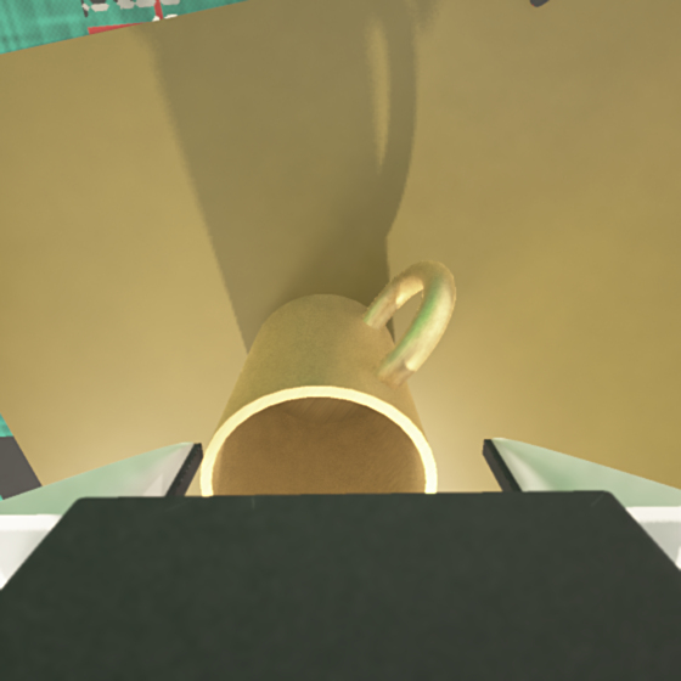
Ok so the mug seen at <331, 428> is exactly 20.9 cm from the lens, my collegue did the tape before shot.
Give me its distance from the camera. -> 20.9 cm
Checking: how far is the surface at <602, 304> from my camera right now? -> 19.6 cm
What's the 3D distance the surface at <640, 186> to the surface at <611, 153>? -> 2 cm
